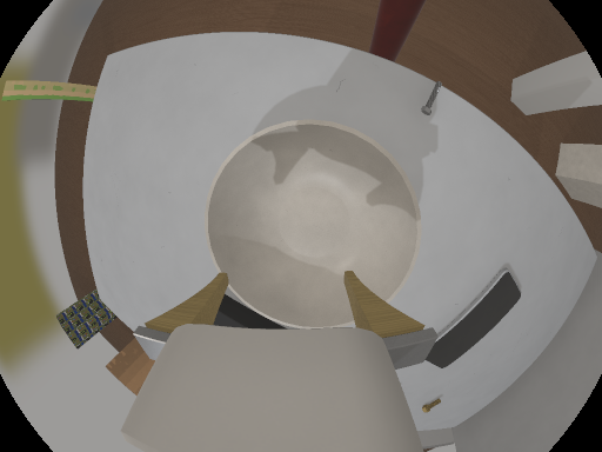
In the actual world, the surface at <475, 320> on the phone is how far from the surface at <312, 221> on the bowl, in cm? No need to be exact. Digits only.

22

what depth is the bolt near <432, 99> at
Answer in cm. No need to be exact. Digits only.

12

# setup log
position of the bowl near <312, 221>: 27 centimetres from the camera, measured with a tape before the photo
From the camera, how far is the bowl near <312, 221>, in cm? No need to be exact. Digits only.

27

